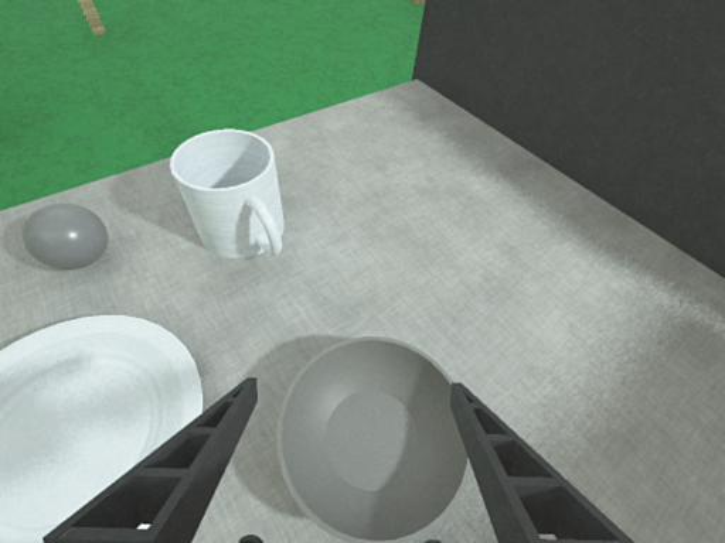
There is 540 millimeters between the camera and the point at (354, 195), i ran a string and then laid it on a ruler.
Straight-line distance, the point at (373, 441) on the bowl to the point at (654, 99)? Around 546 millimeters
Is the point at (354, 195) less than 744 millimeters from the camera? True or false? True
